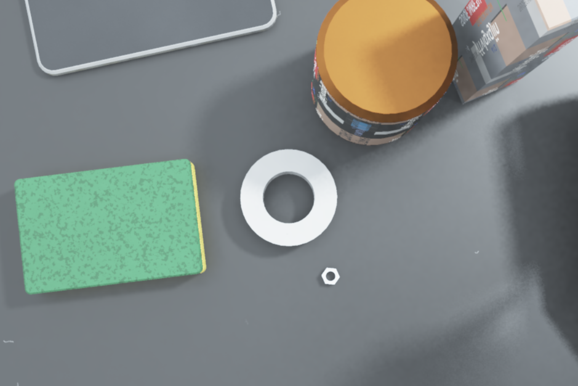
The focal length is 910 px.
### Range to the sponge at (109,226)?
549 millimeters.

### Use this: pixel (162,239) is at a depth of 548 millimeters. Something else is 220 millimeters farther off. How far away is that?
768 millimeters.

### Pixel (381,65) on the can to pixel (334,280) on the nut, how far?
155 millimeters.

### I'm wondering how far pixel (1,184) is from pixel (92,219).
72 millimeters.

